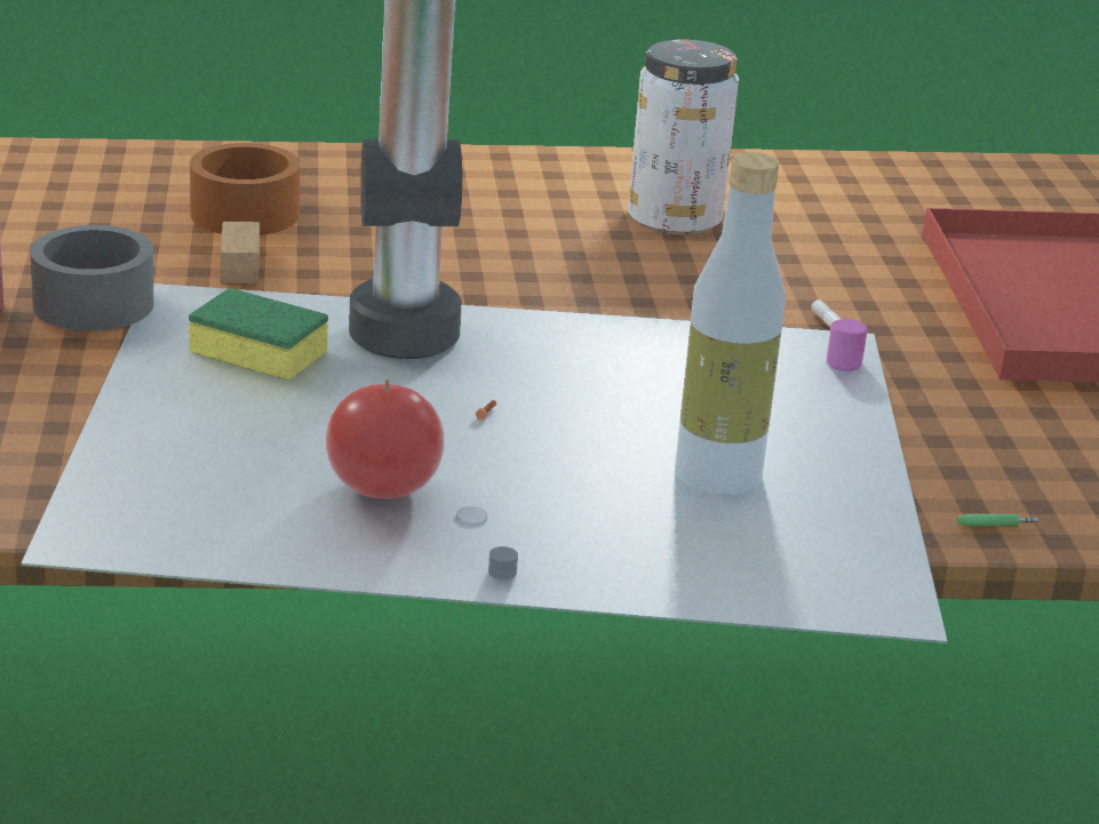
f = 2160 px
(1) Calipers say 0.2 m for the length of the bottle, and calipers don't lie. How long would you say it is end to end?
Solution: 0.2 m
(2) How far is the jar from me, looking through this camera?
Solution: 1.54 m
